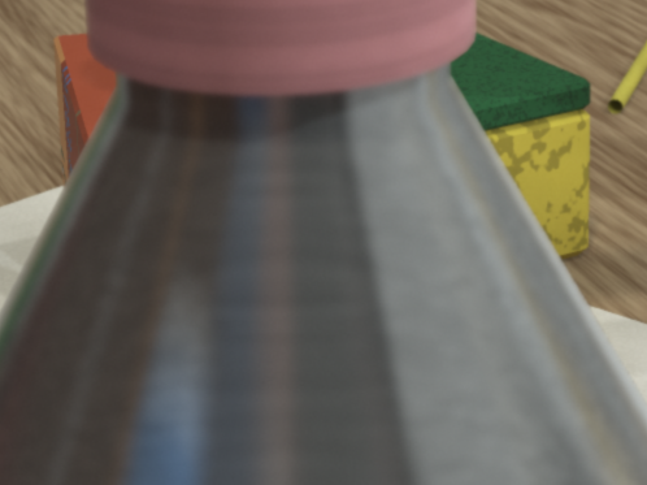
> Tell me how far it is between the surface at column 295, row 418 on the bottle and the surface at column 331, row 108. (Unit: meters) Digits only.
0.023
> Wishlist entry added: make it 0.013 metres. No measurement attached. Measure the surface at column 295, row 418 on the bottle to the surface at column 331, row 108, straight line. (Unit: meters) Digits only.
0.023
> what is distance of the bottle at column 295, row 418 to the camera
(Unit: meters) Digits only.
0.187
